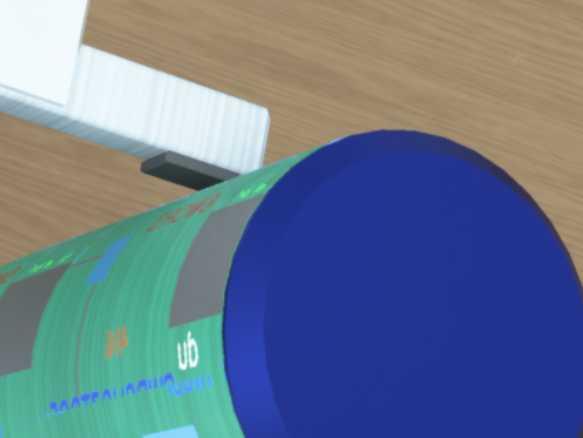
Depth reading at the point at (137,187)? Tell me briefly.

1432 millimetres from the camera.

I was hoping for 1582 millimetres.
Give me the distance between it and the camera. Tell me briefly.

The camera is 1432 millimetres from the point at (137,187).

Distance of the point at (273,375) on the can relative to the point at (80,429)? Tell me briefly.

54 millimetres

